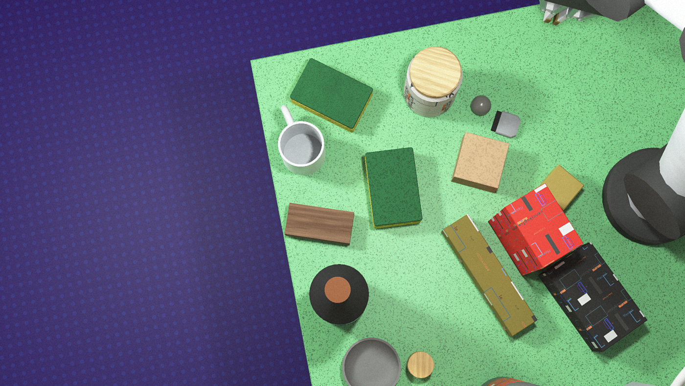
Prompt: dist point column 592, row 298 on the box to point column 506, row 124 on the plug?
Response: 0.28 m or so.

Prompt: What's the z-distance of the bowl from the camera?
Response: Roughly 1.38 m from the viewpoint.

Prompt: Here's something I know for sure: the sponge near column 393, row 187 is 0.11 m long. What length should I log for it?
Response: It's 0.11 m long.

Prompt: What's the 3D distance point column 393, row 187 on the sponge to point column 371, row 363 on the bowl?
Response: Straight line: 0.25 m.

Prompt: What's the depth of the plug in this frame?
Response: The depth is 1.41 m.

